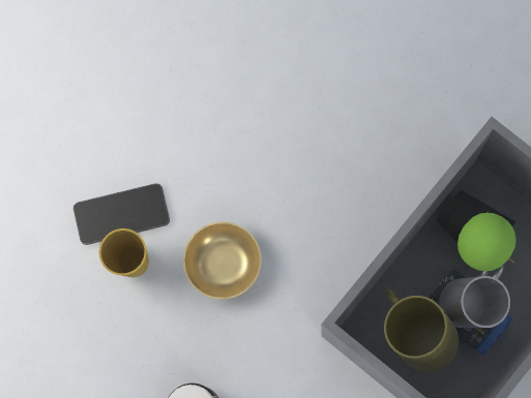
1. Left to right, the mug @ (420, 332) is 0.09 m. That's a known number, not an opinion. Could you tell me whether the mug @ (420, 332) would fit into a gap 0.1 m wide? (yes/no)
Yes
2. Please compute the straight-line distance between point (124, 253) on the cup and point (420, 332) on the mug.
0.42 m
